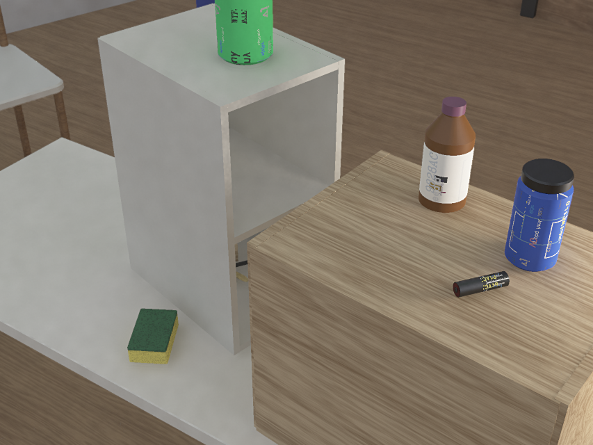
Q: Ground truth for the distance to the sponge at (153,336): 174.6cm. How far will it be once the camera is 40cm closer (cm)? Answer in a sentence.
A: That would be 134.6cm.
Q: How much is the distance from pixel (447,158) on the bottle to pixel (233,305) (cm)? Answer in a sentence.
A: From pixel (447,158) on the bottle to pixel (233,305) it is 57.5cm.
